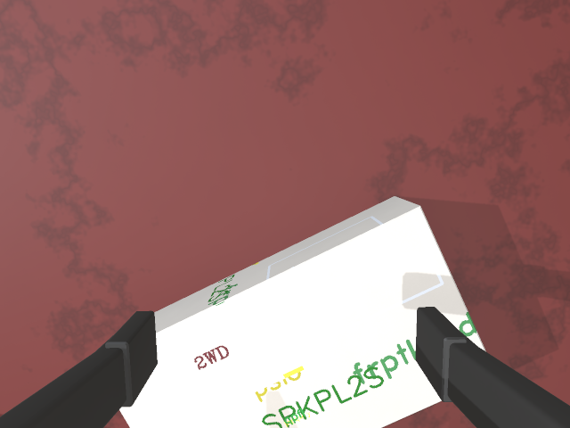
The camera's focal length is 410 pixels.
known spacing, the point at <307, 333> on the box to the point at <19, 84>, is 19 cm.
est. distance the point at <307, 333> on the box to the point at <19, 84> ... 19 cm
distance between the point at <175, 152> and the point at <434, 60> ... 14 cm
